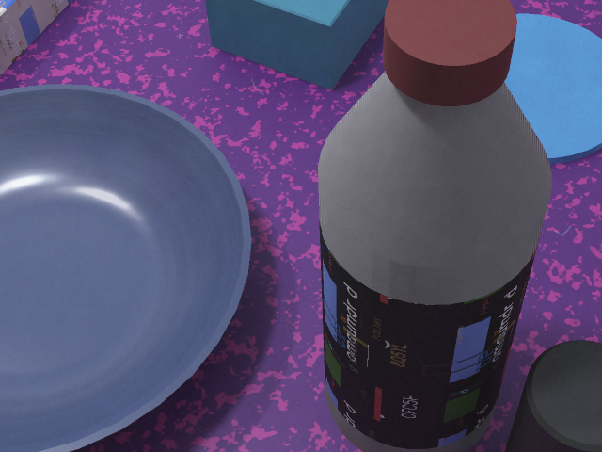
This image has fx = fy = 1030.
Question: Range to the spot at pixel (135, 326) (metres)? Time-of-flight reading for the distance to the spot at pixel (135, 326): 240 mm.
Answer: In camera coordinates, the spot at pixel (135, 326) has a depth of 0.24 m.

